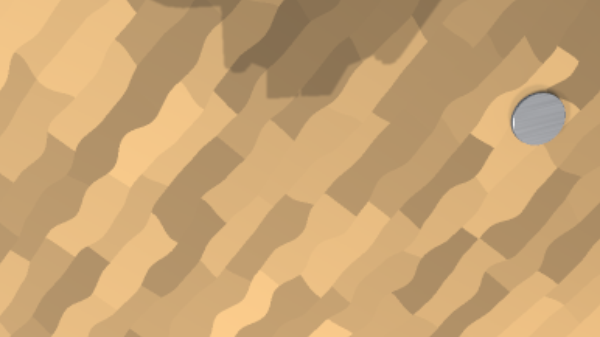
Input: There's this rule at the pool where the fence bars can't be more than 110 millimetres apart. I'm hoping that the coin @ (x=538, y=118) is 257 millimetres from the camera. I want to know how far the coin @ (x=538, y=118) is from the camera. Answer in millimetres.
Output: 224
